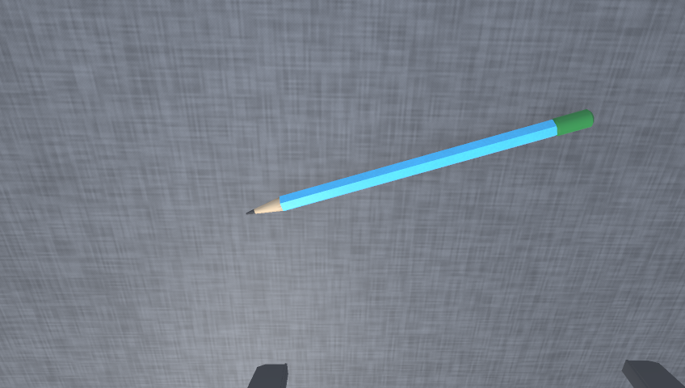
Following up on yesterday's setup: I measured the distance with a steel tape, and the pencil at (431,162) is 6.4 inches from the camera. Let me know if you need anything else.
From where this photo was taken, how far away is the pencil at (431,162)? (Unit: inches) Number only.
6.4
